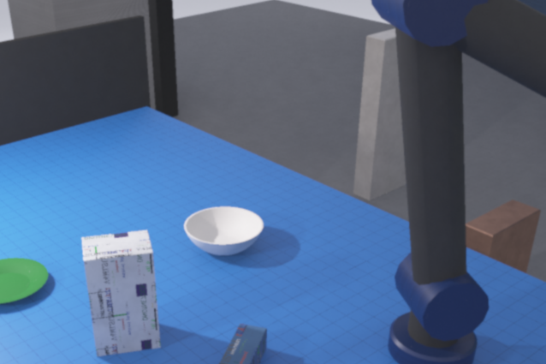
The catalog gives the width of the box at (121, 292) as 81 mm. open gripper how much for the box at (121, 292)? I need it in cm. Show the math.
Physical size = 8.1 cm, as given
So the width is 8.1 cm.
